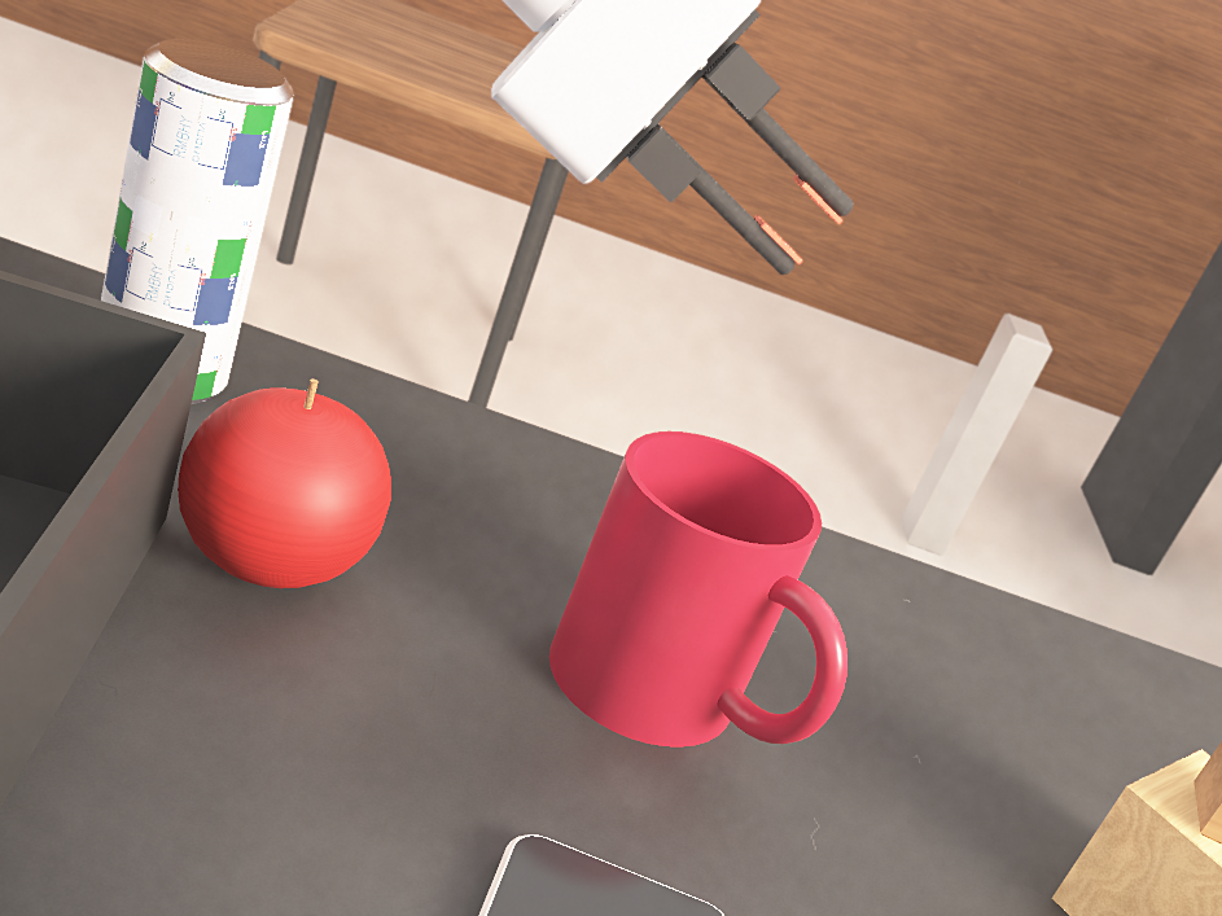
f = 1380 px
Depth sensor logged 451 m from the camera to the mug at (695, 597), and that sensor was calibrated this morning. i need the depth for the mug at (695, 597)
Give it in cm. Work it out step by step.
451 m can't be right, so I'll go by the picture.
Real span ≈ 9.4 cm
Edges: (587, 554), (847, 655)
Span in pixels = √((847 − 587)² + (655 − 554)²) = 279 px
Depth = focal length × real span / span in pixels = 1380 × 9.4 / 279 = 46.5 cm
